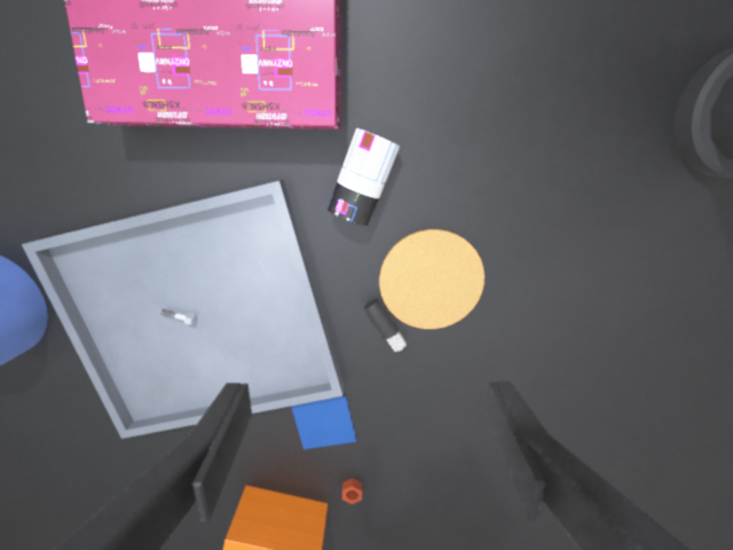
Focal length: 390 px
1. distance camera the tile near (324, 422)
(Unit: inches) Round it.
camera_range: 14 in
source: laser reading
14
